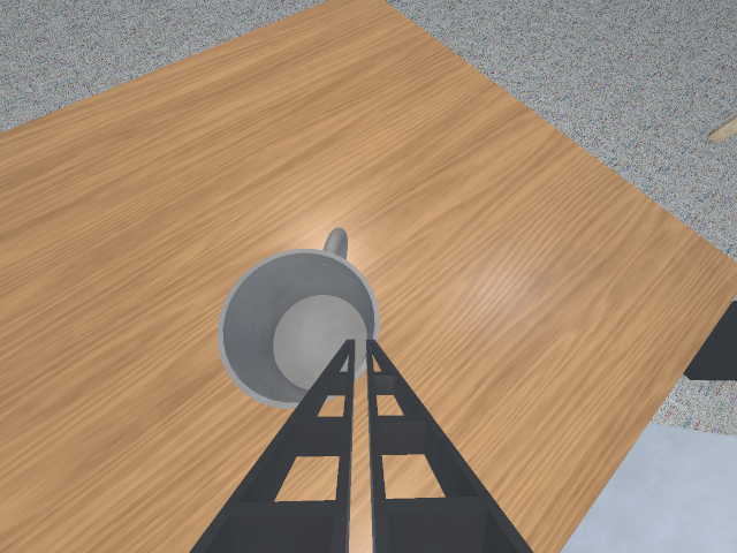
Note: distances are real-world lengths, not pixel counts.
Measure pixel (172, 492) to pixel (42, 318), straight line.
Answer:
19.4 cm
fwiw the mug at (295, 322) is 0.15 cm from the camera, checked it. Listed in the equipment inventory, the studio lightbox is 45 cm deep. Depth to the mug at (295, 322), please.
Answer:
That 0.15 cm doesn't fit this picture. I'd estimate 24 cm.
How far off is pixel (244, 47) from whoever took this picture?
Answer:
37.2 cm
